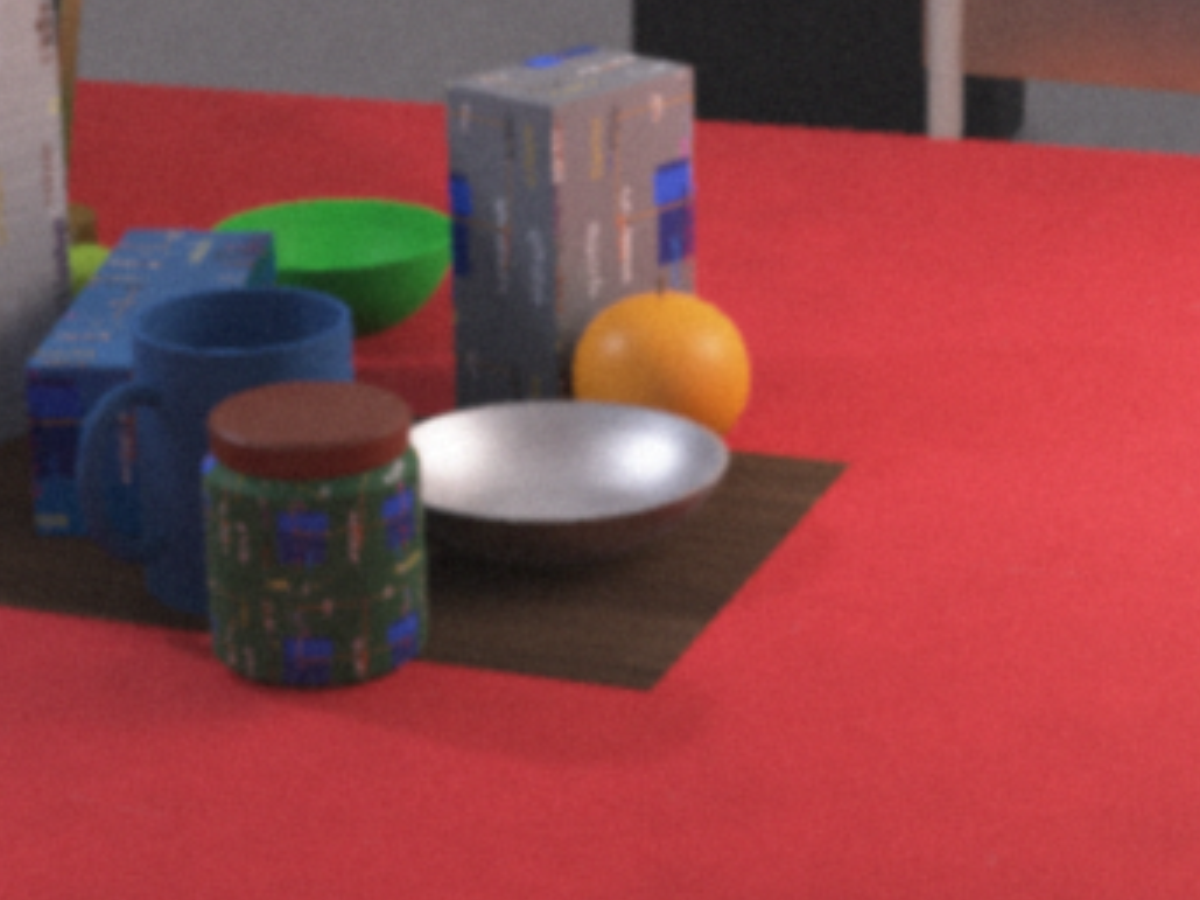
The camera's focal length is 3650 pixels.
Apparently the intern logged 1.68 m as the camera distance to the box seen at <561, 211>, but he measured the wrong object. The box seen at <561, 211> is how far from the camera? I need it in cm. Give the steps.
Real span ≈ 11.0 cm
Edges: (453, 231), (691, 223)
Apparent span = √((691 − 453)² + (231 − 223)²) = 238 px
Distance from the camera = focal length × real span / apparent span = 3650 × 11.0 / 238 = 168.7 cm
